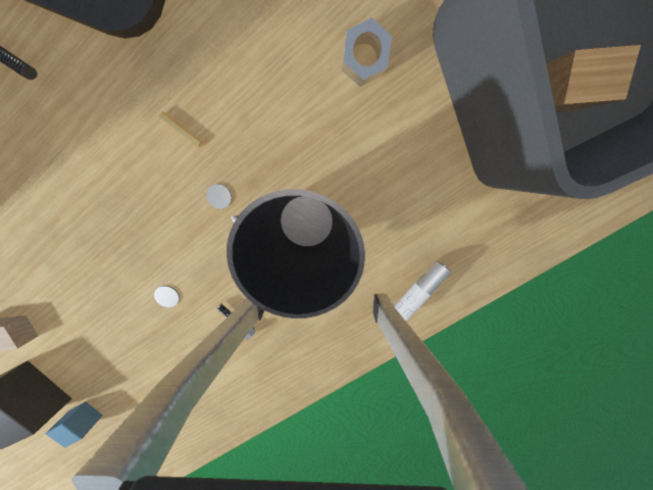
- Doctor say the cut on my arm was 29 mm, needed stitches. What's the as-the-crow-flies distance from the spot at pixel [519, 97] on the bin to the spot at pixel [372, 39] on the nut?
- roughly 107 mm
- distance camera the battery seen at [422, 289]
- Maybe 230 mm.
